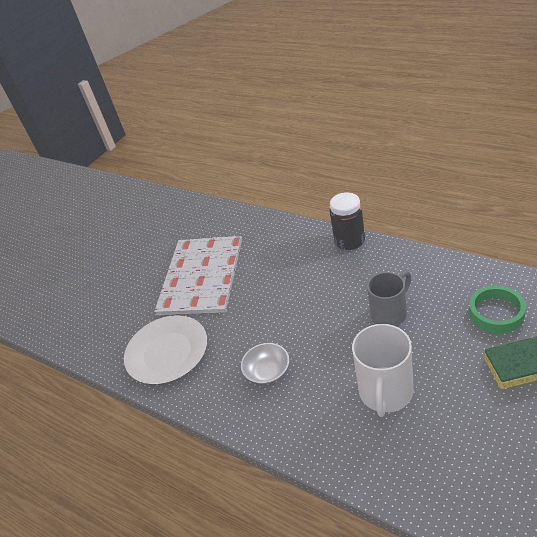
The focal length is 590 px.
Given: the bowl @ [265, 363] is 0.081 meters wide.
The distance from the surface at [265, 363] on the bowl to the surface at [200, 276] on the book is 0.276 meters.
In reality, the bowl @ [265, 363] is 0.081 meters wide.
